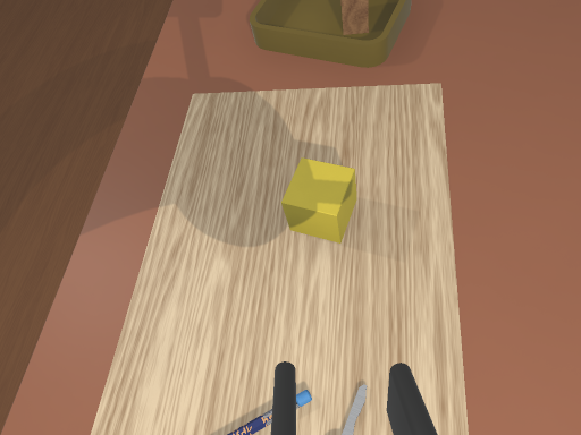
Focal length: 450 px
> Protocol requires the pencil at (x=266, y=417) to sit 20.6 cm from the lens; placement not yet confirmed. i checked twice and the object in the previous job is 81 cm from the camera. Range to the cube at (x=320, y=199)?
31.8 cm
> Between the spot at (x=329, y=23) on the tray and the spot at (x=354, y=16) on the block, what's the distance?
4 cm
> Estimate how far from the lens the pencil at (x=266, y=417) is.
28.3 cm
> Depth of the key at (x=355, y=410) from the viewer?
28 cm
